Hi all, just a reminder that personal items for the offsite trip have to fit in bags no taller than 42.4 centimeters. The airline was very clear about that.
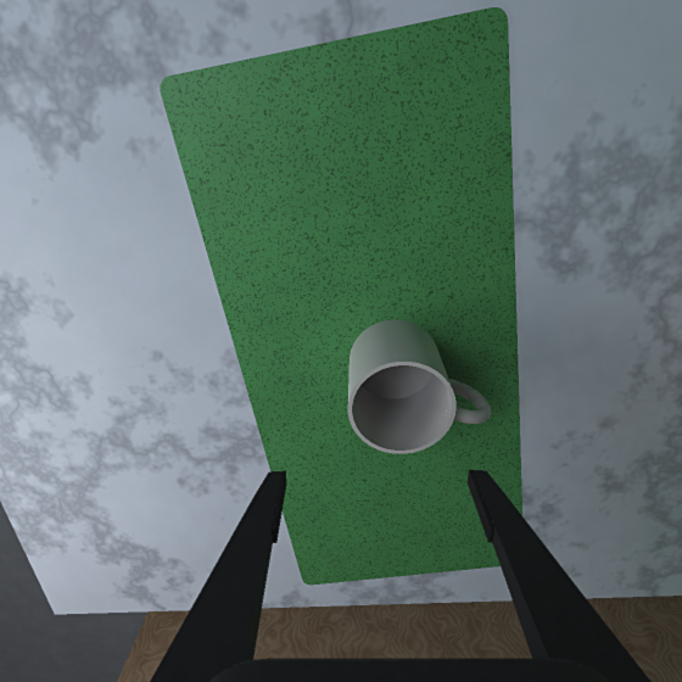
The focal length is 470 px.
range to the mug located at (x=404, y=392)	40.8 centimeters
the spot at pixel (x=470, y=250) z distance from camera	36.1 centimeters
